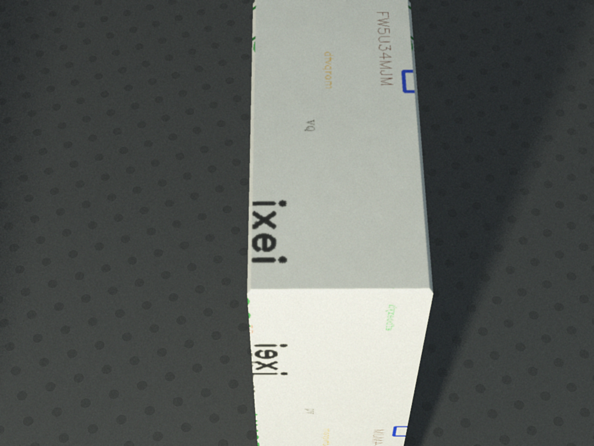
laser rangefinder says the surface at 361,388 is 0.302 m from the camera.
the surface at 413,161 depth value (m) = 0.28
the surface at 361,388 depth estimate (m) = 0.302
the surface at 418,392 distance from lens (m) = 0.431
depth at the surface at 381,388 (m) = 0.302
